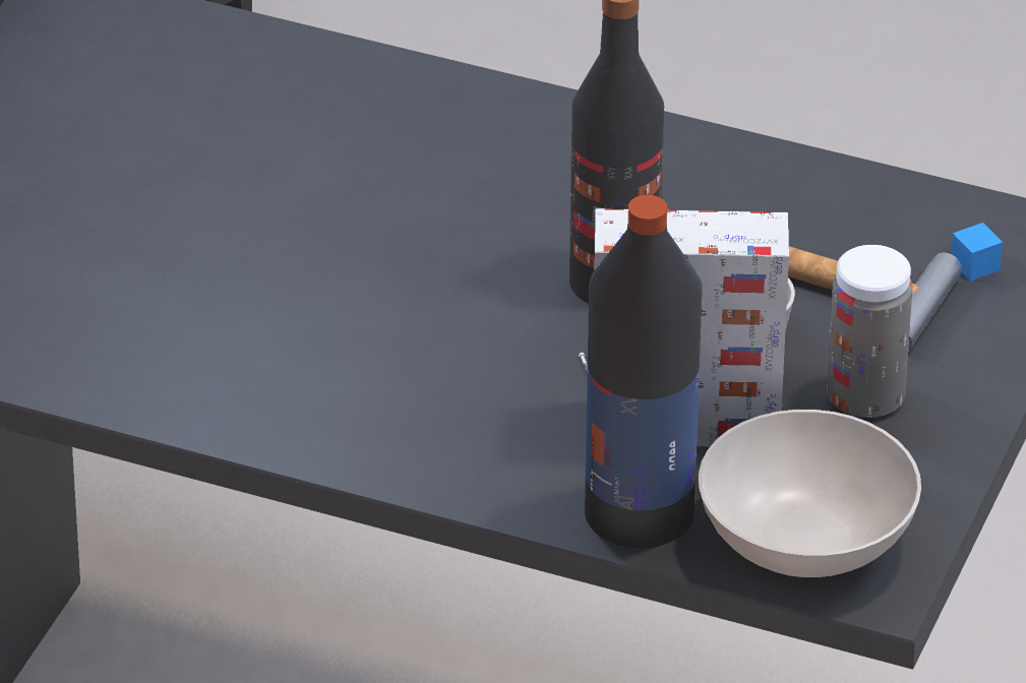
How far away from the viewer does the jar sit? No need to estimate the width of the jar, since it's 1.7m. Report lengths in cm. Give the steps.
1.7m can't be right, so I'll go by the picture.
Physical size: about 6.3 cm
Endpoints: (830, 329), (908, 334)
Apparent size = sqrt((908 - 830)^2 + (334 - 329)^2) = 78 px
Focal length: about 5360 px
Distance from the camera = focal length * physical size / apparent size = 5360 * 6.3 / 78 = 432.9 cm
